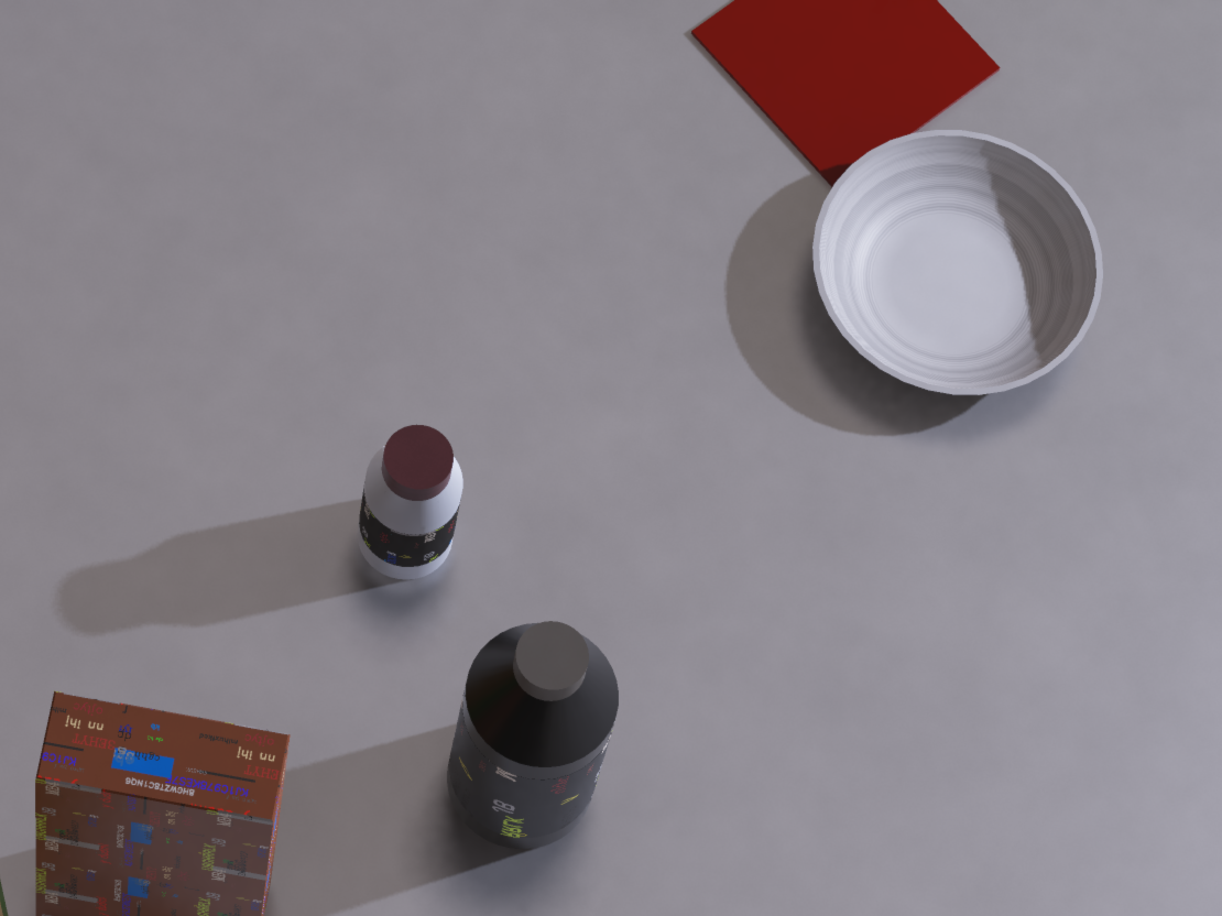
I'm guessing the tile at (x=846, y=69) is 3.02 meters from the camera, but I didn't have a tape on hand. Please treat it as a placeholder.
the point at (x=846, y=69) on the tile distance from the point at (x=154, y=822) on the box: 0.55 meters
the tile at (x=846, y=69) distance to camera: 2.37 meters
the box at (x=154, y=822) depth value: 2.03 meters
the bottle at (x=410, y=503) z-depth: 2.19 meters
